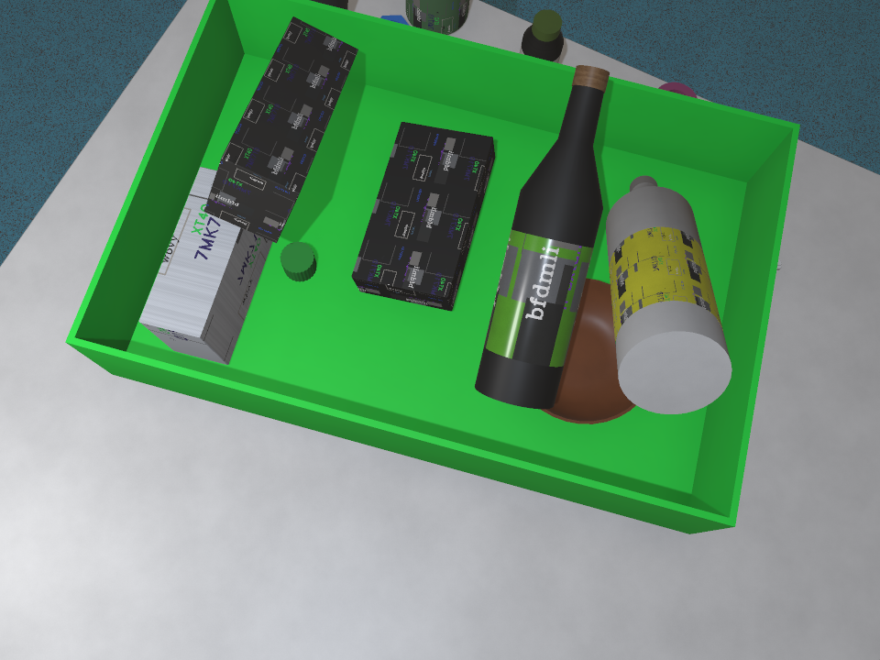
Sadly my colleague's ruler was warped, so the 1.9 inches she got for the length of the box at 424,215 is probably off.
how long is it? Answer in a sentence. It measures roughly 7.5 inches.
